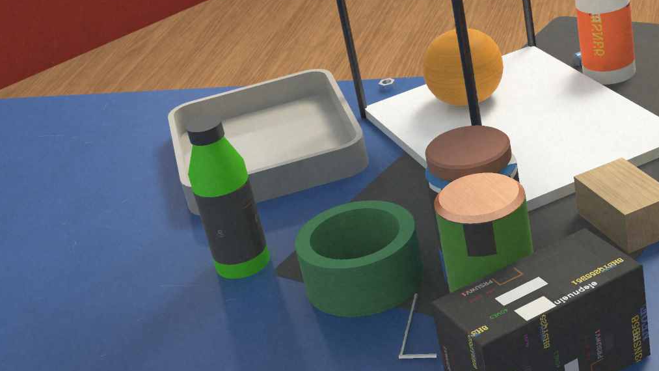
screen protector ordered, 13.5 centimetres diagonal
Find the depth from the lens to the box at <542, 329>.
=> About 78.8 centimetres
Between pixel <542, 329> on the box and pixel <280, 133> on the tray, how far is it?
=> About 54 centimetres
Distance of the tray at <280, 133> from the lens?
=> About 126.8 centimetres
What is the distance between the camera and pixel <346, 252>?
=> About 103 centimetres
